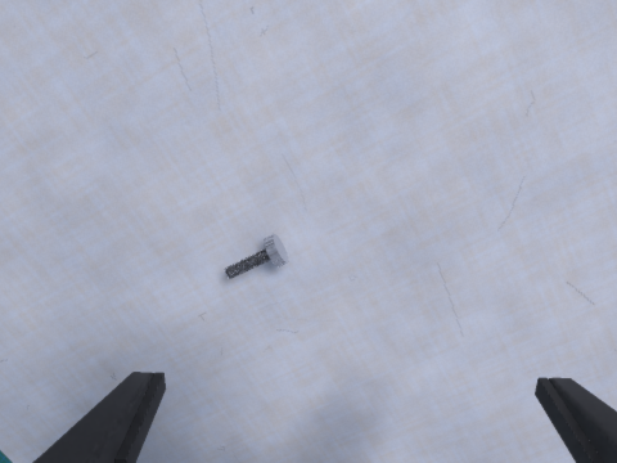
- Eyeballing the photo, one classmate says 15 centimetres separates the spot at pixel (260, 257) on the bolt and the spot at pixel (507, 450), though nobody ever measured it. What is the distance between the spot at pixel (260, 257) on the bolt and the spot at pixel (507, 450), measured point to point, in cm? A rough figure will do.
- approx. 17 centimetres
